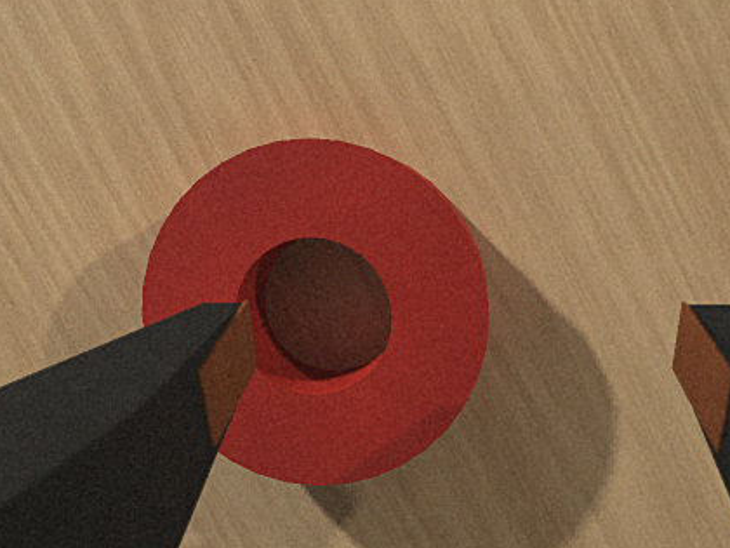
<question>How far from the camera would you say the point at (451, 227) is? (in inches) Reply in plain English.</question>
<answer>Looks like 5.1 inches.</answer>
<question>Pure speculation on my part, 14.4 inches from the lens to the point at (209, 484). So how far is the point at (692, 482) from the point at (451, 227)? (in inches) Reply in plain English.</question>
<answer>I get 3.2 inches.</answer>
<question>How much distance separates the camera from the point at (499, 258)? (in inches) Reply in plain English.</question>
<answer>About 5.8 inches from the camera.</answer>
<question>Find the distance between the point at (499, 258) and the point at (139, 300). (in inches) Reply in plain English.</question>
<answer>About 3.3 inches.</answer>
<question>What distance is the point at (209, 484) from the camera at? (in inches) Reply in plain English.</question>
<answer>Approximately 6.5 inches.</answer>
